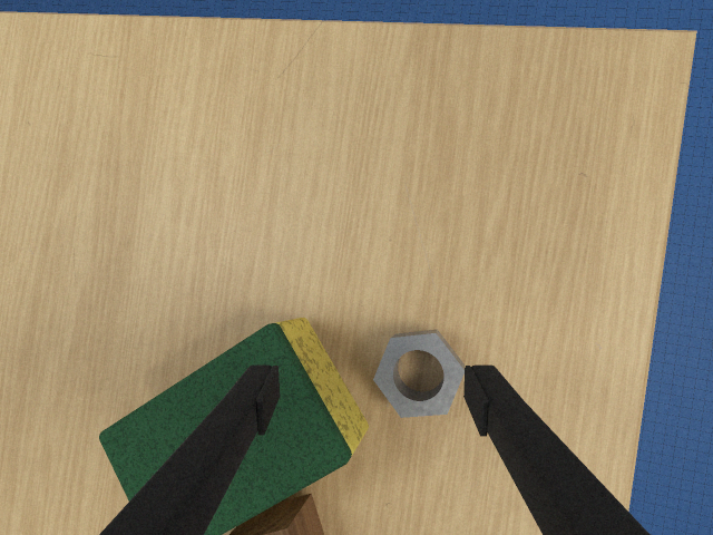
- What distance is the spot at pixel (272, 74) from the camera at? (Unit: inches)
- 8.6 inches
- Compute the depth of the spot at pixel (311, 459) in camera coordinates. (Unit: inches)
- 6.5 inches
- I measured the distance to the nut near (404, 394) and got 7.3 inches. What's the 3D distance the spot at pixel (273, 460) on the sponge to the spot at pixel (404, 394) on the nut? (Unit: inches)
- 2.2 inches
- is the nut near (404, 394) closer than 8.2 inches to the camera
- yes
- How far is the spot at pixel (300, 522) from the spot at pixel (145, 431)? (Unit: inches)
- 2.9 inches
